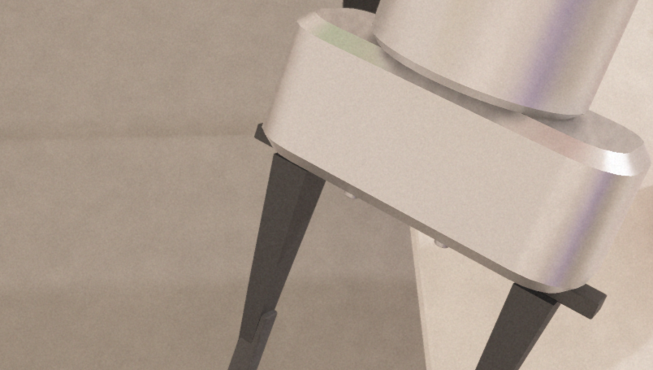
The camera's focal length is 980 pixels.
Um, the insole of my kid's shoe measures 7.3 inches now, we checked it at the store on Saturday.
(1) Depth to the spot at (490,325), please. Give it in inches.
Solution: 28
